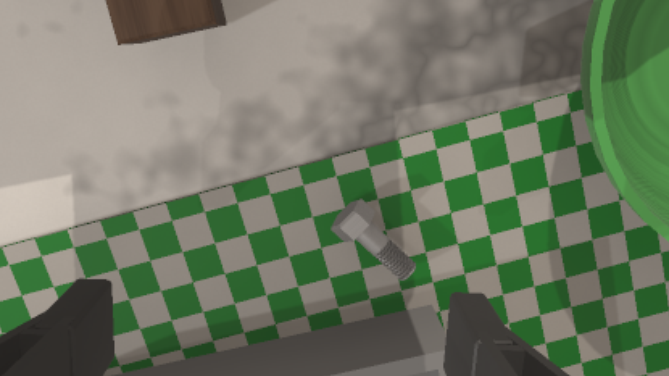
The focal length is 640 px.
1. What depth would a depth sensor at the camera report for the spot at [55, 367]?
Approximately 11.8 cm.
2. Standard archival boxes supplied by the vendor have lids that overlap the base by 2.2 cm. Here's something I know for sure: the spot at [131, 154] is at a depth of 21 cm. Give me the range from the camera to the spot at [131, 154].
21 cm.
